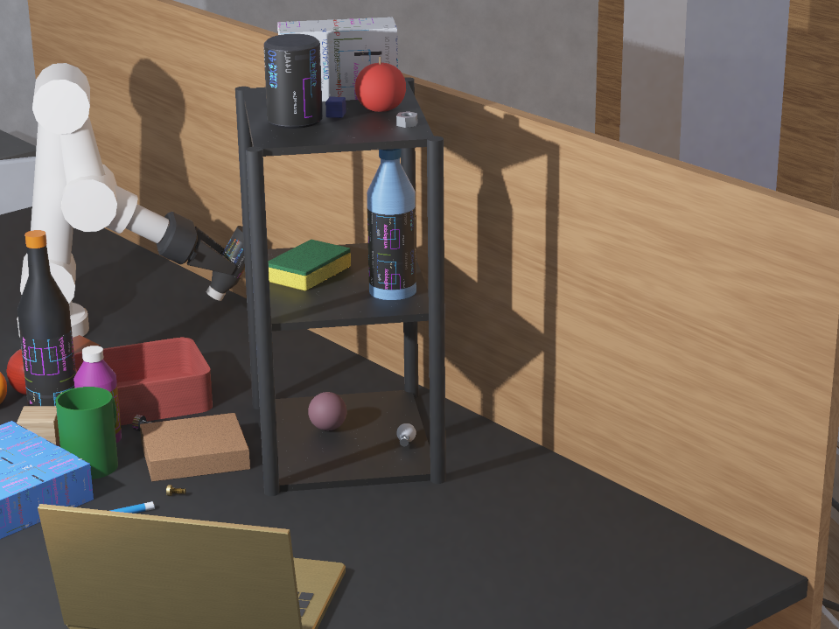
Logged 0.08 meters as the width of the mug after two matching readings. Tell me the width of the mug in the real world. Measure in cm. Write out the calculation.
Actual span ≈ 8.0 cm, as given
So the width is 8.0 cm.
